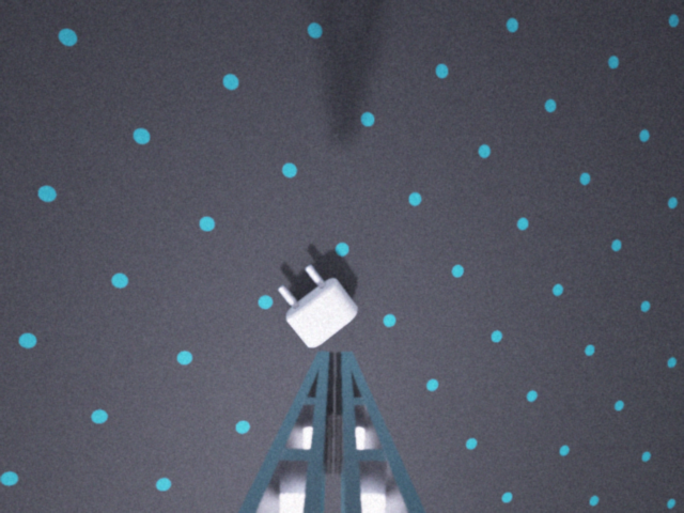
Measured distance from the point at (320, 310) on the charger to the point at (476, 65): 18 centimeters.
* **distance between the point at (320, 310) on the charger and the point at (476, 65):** 18 centimeters
